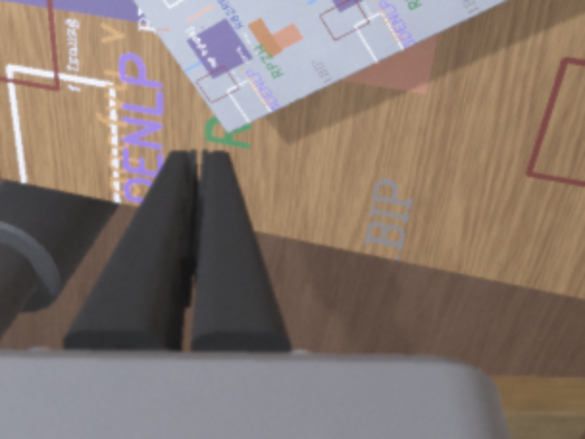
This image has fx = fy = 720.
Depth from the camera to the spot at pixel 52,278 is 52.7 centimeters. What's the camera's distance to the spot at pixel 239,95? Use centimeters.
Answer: 37.4 centimeters
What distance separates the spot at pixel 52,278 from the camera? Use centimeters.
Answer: 52.7 centimeters
